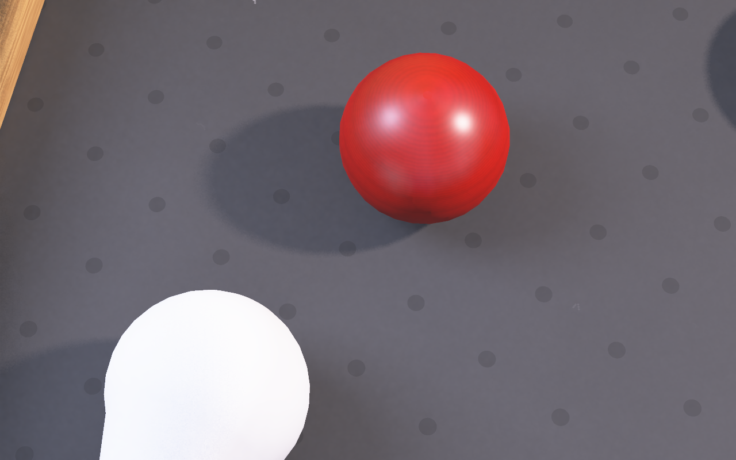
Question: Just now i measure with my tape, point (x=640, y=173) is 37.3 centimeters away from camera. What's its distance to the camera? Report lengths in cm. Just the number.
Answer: 37.3

